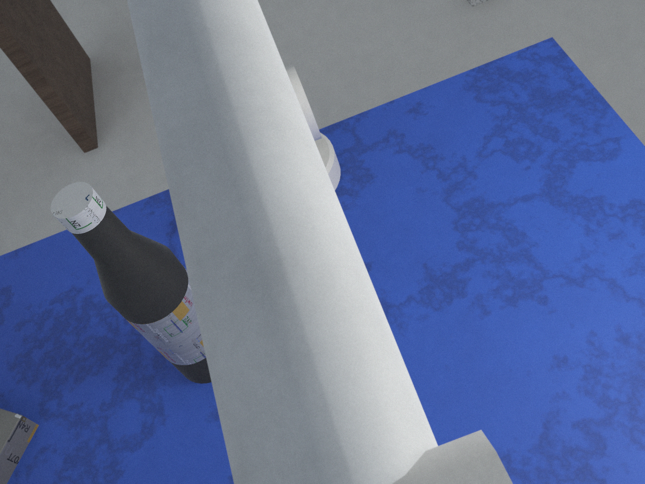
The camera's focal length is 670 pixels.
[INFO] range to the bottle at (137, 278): 18.8 inches
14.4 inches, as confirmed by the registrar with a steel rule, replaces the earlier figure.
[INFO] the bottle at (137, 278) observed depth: 14.4 inches
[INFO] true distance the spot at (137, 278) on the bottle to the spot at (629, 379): 11.3 inches
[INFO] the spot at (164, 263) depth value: 14.9 inches
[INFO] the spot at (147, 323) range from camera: 15.3 inches
